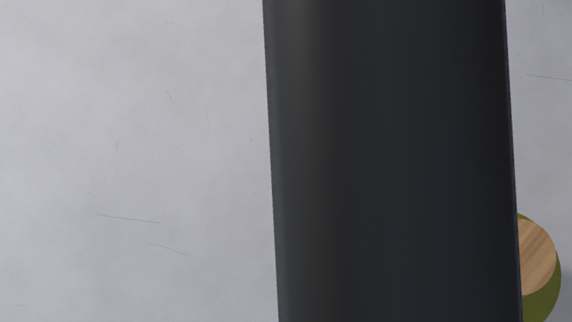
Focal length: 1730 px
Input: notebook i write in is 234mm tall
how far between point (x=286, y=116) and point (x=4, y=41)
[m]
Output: 0.646
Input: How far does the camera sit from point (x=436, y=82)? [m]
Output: 0.289
